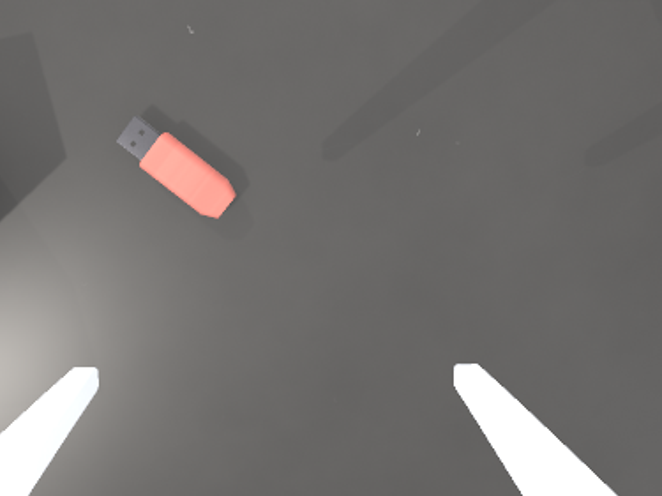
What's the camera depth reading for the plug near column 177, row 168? 183 millimeters
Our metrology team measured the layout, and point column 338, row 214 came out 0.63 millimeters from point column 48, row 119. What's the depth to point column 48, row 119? 184 millimeters
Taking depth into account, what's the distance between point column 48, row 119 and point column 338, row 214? That 0.63 millimeters doesn't fit this picture. I'd estimate 116 millimeters.
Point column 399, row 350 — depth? 217 millimeters
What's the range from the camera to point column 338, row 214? 200 millimeters
